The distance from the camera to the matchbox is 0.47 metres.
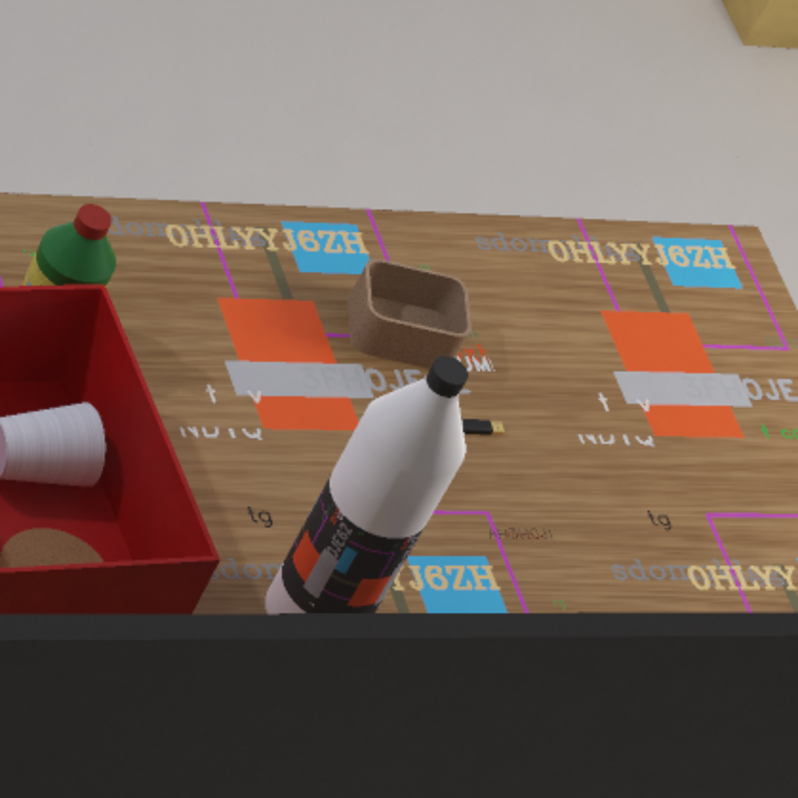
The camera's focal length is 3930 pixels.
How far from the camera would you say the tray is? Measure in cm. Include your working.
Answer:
Physical span ≈ 11.2 cm
Endpoints: (349, 301), (470, 329)
Span in pixels = √((470 - 349)² + (329 - 301)²) = 124 px
Depth = focal length · physical span / span in pixels = 3930 · 11.2 / 124 = 355.0 cm
